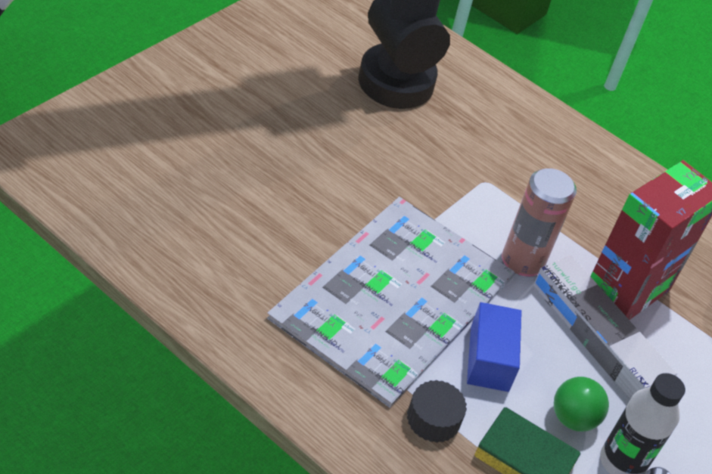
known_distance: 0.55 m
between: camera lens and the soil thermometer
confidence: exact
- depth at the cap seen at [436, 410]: 1.14 m
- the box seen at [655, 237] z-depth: 1.18 m
